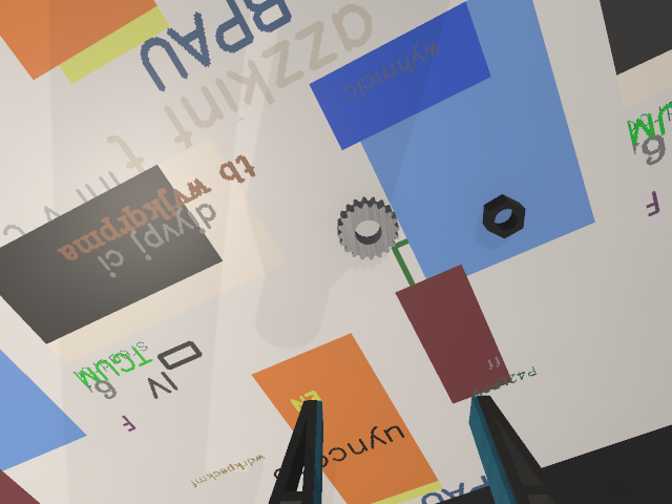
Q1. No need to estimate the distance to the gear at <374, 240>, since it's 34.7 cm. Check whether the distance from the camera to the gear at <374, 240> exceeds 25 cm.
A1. Yes.

